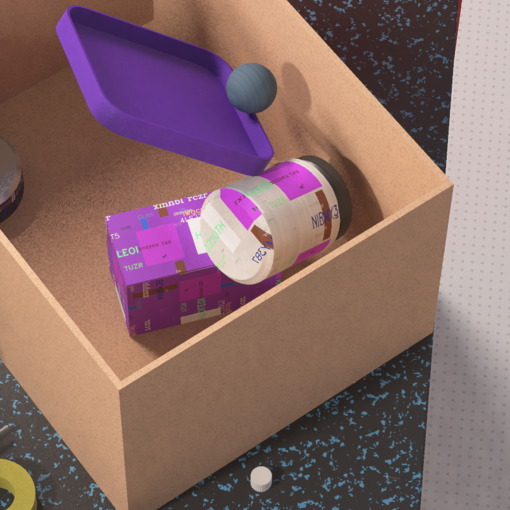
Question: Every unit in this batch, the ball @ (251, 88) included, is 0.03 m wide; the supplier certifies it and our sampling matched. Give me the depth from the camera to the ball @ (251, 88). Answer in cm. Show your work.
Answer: Physical size ≈ 3.0 cm (your figure)
Opposite edges: (226, 88), (276, 88)
Size in pixels = 276 - 226 = 50 px
Focal length ≈ 2420 px
Depth = focal length × physical size / size in pixels = 2420 × 3.0 / 50 = 145.2 cm
